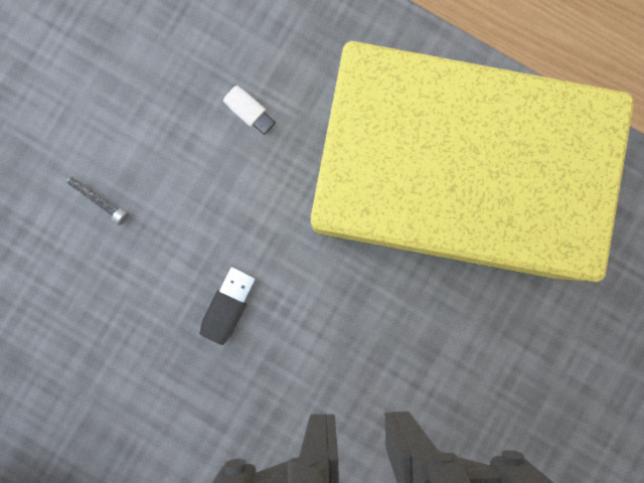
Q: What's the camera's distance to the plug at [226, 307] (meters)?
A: 0.211 metres
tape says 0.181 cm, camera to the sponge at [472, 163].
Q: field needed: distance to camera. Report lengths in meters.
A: That 0.181 cm doesn't fit this picture. I'd estimate 0.181 metres.
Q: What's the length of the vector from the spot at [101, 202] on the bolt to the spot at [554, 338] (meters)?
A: 0.215 metres
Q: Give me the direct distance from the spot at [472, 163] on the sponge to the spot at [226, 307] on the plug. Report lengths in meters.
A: 0.119 metres
